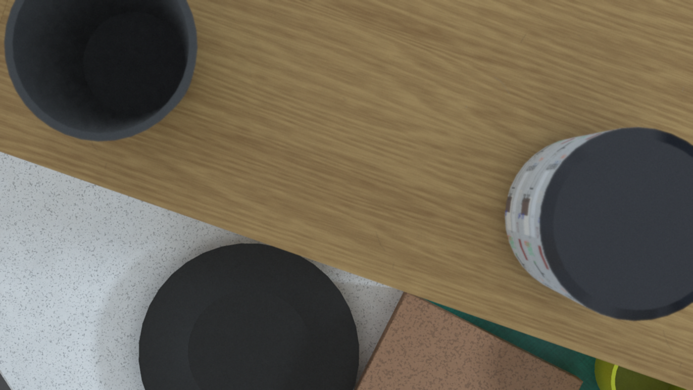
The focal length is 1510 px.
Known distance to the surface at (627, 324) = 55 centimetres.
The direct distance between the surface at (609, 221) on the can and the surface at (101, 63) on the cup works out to 20 centimetres.
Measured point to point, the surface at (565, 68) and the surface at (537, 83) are 1 centimetre apart.
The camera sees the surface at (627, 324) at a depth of 55 centimetres.
